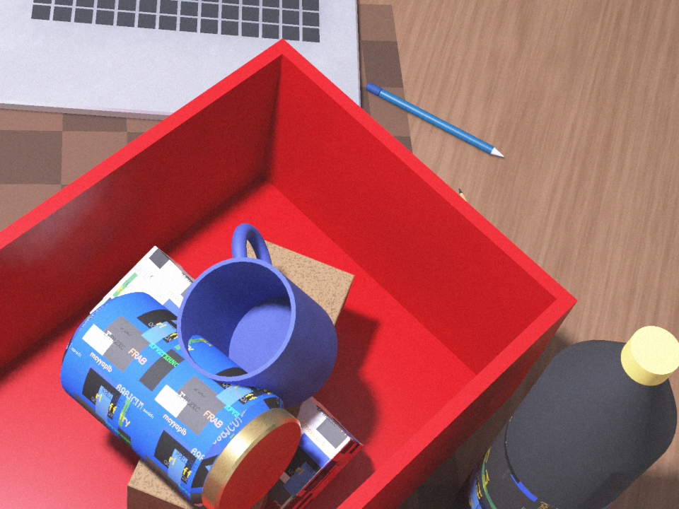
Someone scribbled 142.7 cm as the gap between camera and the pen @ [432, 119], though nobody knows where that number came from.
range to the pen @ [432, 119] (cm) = 114
